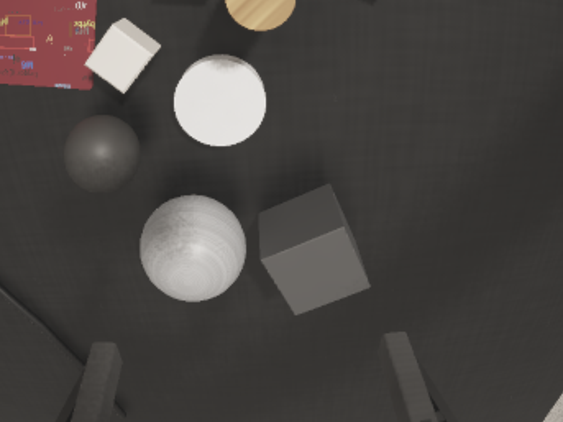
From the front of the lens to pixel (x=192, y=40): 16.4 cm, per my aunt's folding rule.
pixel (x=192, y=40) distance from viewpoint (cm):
16.4
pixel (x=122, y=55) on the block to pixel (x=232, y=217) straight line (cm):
7.8
